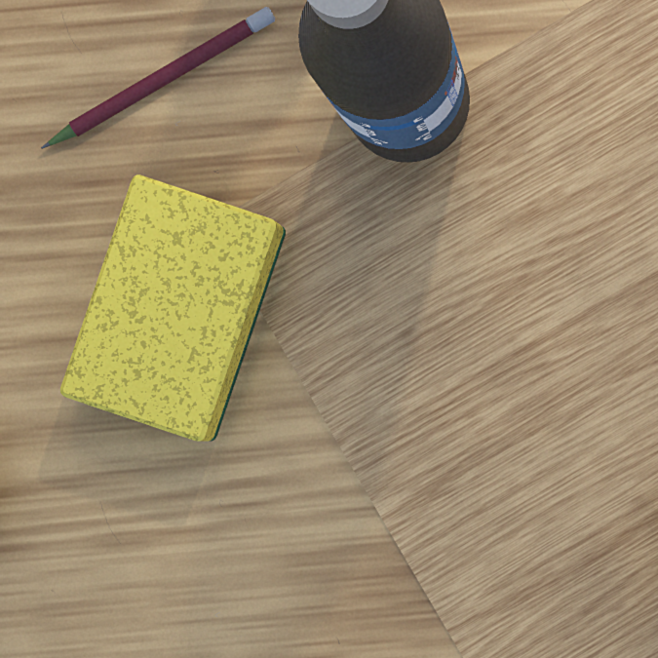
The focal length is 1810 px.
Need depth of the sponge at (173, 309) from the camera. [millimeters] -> 829 mm
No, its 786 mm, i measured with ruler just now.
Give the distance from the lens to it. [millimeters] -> 786 mm
